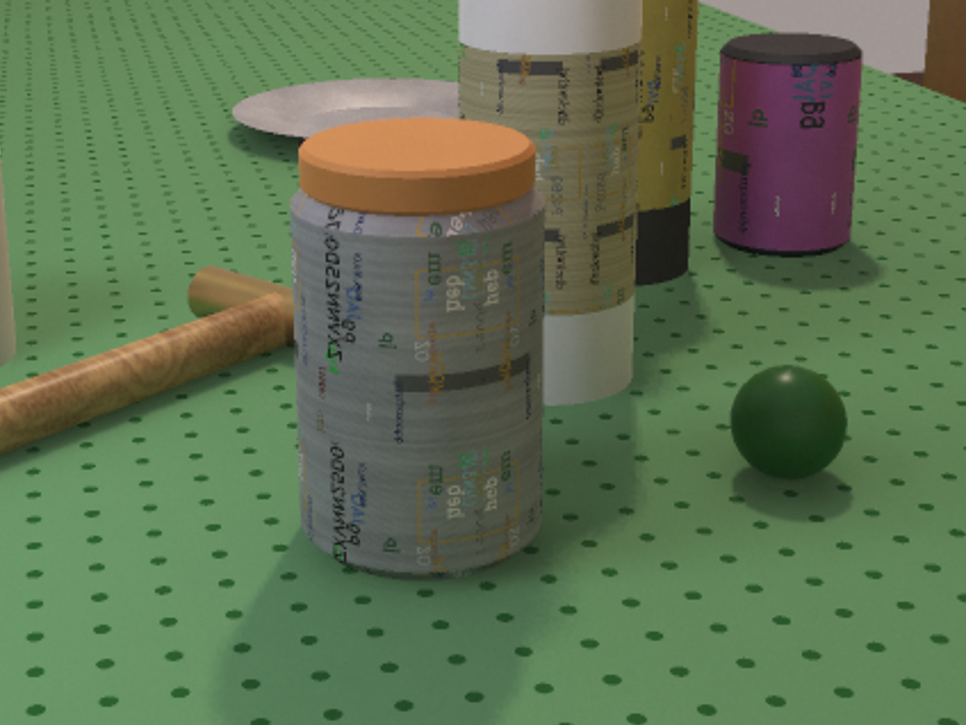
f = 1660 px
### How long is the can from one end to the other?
Looks like 4.7in.

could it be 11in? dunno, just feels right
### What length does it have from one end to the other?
It measures roughly 4.7in.

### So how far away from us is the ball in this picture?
It's 23.9in away.

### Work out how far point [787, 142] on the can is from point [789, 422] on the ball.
They're about 11.7in apart.

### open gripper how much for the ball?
Roughly 1.6in.

